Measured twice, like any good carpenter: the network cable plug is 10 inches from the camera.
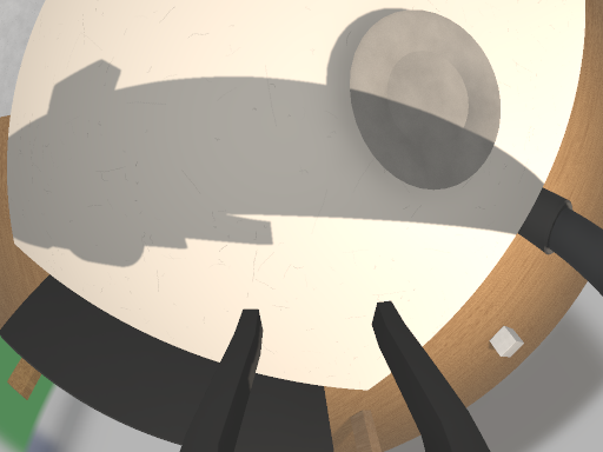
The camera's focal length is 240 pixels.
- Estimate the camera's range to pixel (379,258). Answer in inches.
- 8.3 inches
